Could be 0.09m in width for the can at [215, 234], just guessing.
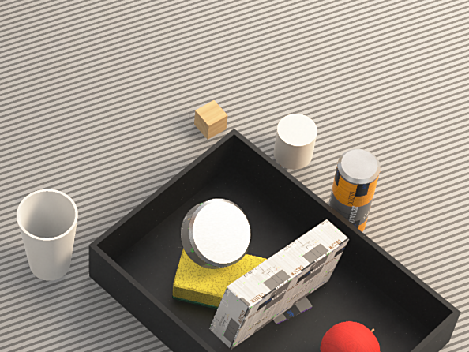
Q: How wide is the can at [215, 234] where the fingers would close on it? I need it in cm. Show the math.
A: Distance ≈ 192.5 cm
Edge pixels: (182, 245), (249, 223)
Apparent size = √((249 - 182)² + (245 - 223)²) = 71 px
Focal length ≈ 1550 px
True size = distance · apparent size / focal length = 192.5 · 71 / 1550 = 8.8 cm
